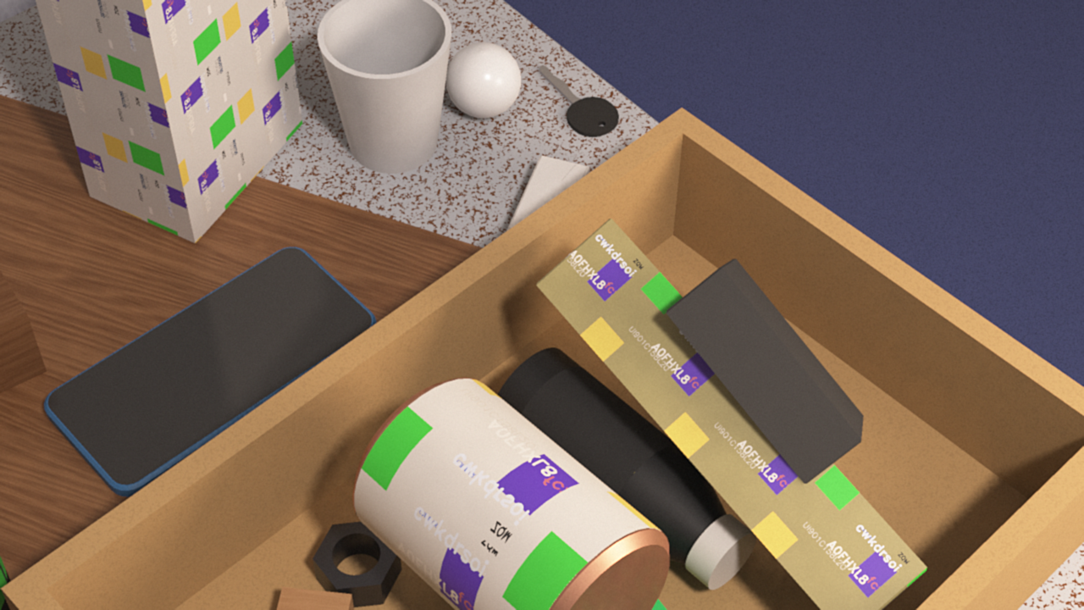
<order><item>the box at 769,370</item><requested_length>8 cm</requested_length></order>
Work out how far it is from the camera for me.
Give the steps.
Physical span ≈ 8.9 cm
Endpoints: (699, 283), (840, 458)
Apparent span = √((840 - 699)² + (458 - 283)²) = 225 px
Focal length ≈ 1770 px
Distance from the camera = focal length · physical span / apparent span = 1770 · 8.9 / 225 = 70.0 cm
